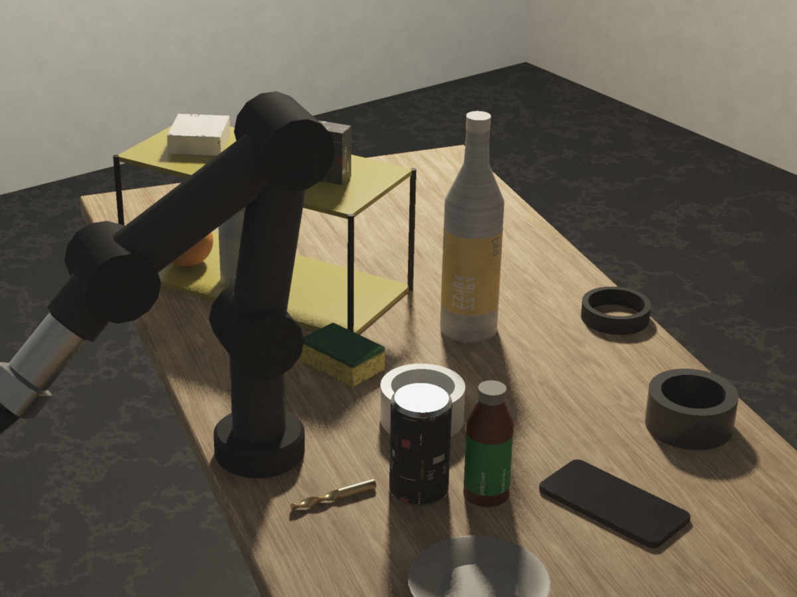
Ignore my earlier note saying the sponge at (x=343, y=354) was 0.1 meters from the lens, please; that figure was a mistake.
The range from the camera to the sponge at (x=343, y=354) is 1.8 meters.
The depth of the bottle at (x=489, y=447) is 1.6 meters.
